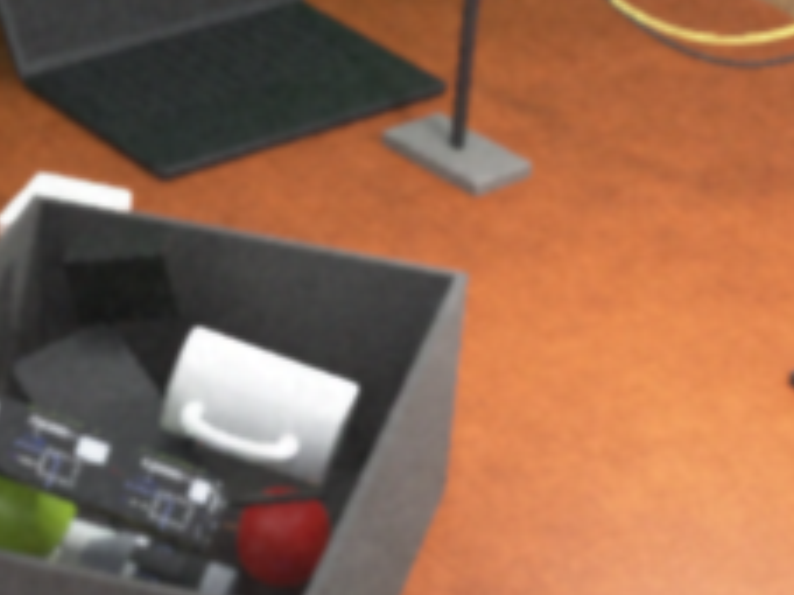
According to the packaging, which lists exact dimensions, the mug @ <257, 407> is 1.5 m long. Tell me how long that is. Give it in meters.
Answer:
About 0.11 m, going by the photo. Is 1.5 m a typo?
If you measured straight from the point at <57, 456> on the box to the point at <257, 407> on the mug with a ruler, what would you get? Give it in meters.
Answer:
0.2 m
